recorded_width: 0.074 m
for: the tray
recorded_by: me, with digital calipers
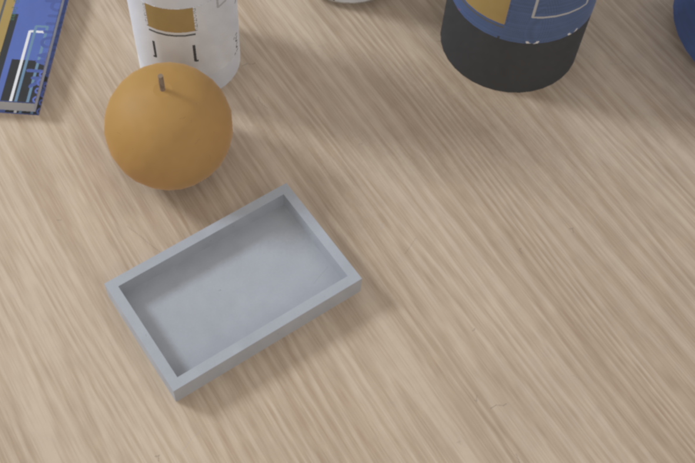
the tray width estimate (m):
0.074
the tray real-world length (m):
0.115
